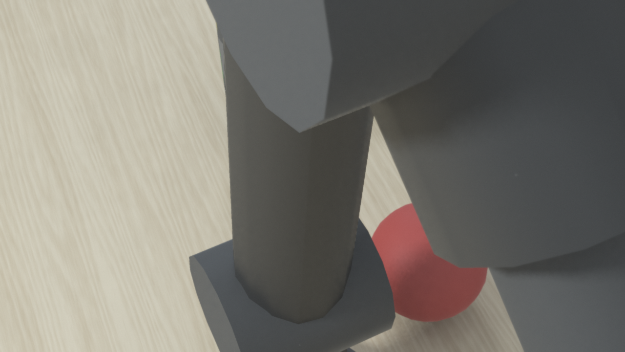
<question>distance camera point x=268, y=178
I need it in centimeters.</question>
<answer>The camera is 43.6 centimetres from point x=268, y=178.</answer>
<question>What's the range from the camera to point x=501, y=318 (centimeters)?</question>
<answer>Roughly 74.7 centimetres.</answer>
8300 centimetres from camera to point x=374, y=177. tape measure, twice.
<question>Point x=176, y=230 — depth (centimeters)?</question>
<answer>Depth: 80.4 centimetres.</answer>
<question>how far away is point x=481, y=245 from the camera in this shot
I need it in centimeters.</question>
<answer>Around 20 centimetres.</answer>
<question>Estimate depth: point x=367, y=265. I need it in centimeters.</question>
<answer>Depth: 55.5 centimetres.</answer>
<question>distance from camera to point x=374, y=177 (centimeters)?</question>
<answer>Roughly 83.1 centimetres. The 8300 centimetres figure must have the wrong number or unit.</answer>
